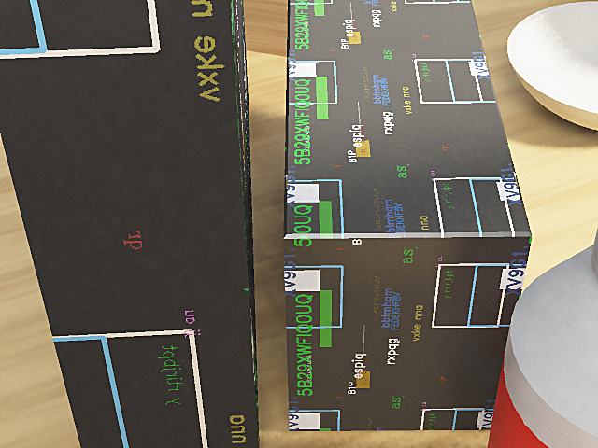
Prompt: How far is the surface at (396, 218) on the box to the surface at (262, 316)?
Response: Just about 9.4 centimeters.

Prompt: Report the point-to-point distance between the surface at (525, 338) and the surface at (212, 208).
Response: Around 7.1 centimeters, point to point.

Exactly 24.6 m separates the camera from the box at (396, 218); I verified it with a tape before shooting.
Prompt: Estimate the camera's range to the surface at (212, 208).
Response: Depth: 21.8 centimeters.

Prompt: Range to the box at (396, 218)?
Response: I think there's been a mix-up: it looks like 24.6 centimeters, not 24.6 m.

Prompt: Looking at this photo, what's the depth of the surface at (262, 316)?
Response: That's 32.7 centimeters.

